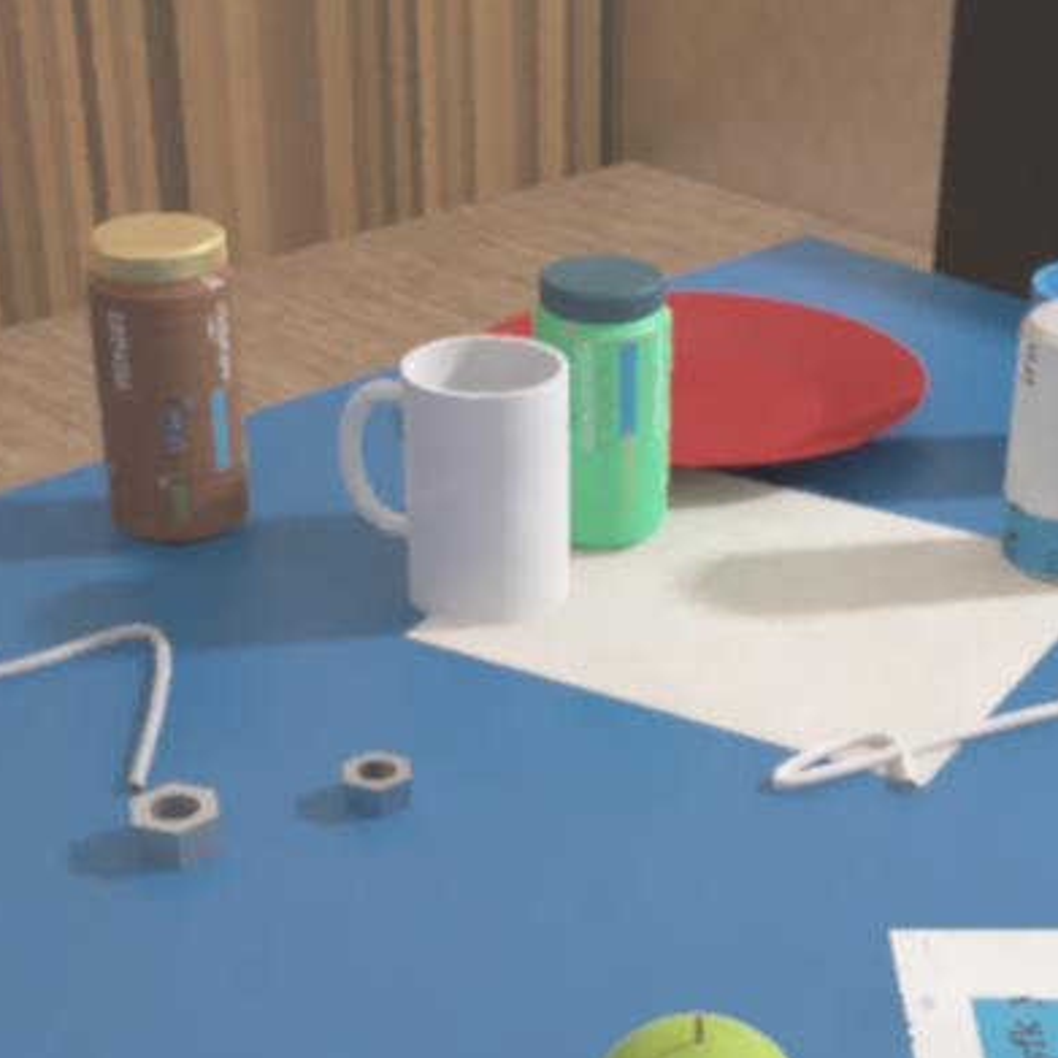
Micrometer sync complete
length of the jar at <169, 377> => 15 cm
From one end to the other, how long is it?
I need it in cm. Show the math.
Actual size = 15.0 cm (given)
So the length is 15.0 cm.
